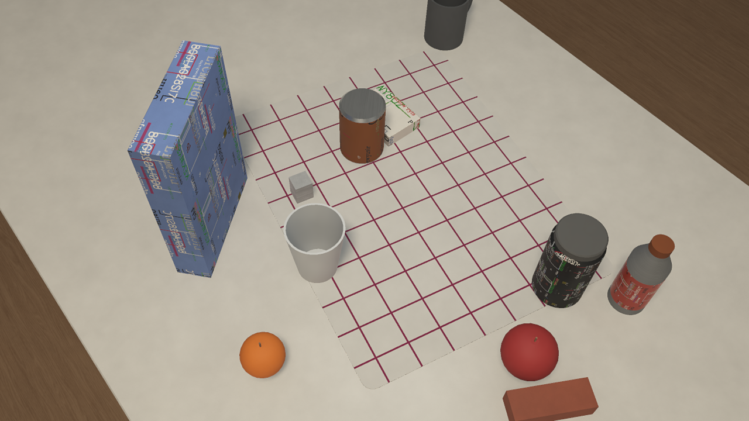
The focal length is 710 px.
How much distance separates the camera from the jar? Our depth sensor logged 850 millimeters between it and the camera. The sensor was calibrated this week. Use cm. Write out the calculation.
Distance from the camera ~ 85.0 cm (as stated)
No estimate is needed, so the answer is 85.0 cm.
